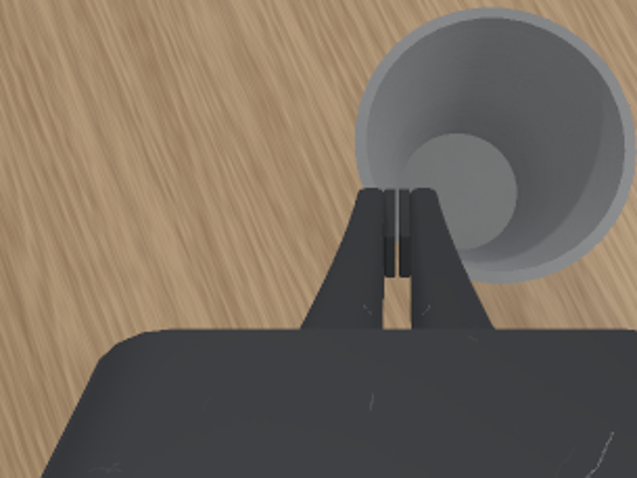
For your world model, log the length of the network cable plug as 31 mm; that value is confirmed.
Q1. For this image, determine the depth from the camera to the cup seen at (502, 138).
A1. 253 mm

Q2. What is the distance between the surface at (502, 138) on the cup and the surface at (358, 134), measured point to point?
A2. 95 mm

